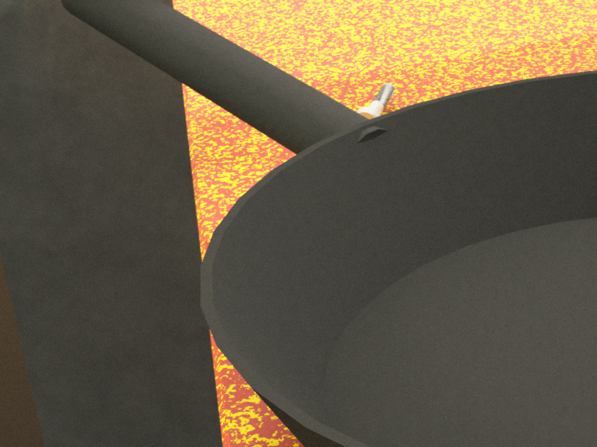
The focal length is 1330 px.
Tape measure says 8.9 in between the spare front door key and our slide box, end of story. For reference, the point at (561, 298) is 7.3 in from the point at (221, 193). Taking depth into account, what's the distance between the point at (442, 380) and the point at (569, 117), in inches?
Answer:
~5.8 in
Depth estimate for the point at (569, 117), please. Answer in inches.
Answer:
~20.5 in
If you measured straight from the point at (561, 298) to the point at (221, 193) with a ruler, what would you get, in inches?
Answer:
7.3 in
